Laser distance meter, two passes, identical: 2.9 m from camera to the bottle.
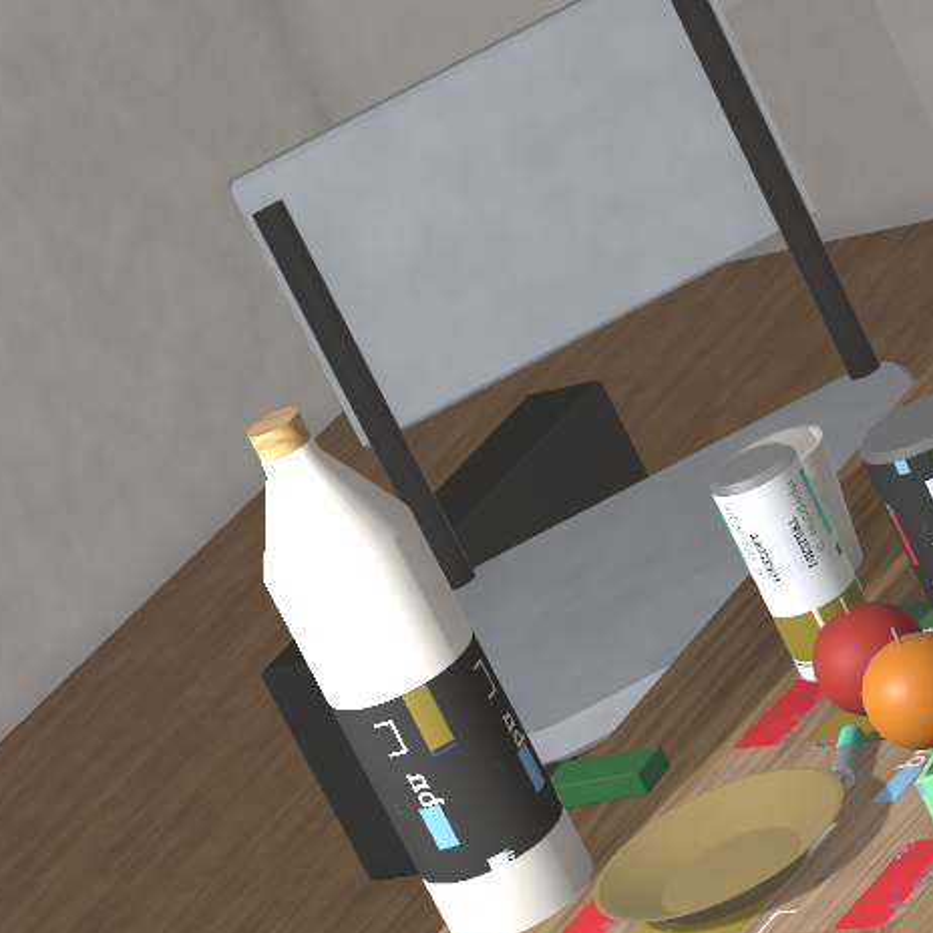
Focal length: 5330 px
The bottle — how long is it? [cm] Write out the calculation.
Depth ≈ 290.0 cm (given)
Opposite edges: (269, 414), (534, 924)
Size in the image = √((534 − 269)² + (924 − 414)²) = 575 px
Real size = depth × size in the image ÷ focal length = 290.0 × 575 ÷ 5330 = 31.3 cm
